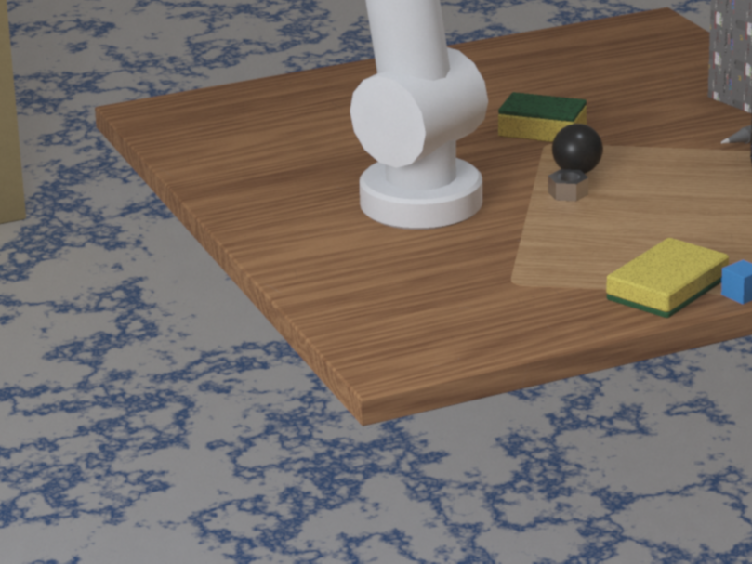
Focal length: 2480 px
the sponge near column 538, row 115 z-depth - 9.3 ft
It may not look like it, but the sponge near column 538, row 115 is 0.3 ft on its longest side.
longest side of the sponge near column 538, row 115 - 0.3 ft
